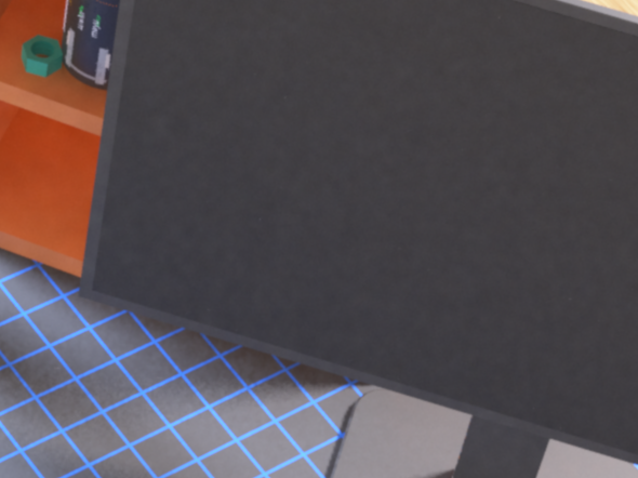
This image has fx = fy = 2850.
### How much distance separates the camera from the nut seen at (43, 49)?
I'd say 2.01 m.

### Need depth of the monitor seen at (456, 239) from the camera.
Roughly 1.82 m.

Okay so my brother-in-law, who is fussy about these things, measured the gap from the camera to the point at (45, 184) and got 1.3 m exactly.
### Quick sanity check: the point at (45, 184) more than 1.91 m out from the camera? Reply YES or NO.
NO

